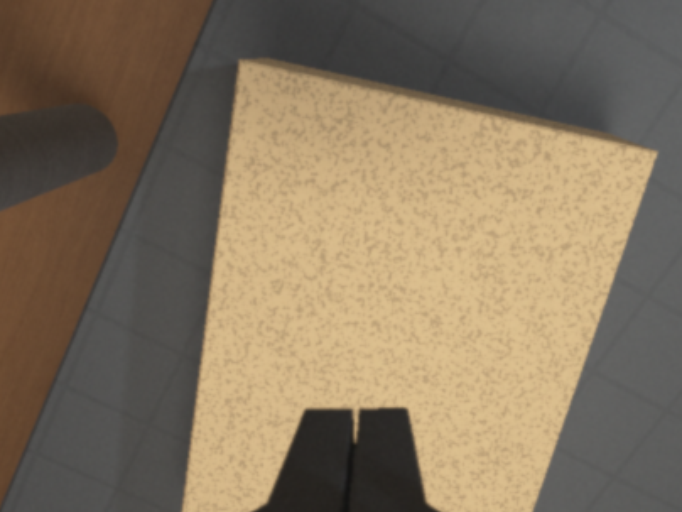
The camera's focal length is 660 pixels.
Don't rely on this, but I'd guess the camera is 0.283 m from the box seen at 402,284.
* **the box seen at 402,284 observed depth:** 0.213 m
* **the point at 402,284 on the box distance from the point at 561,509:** 0.154 m
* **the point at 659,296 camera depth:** 0.258 m
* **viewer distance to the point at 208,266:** 0.269 m
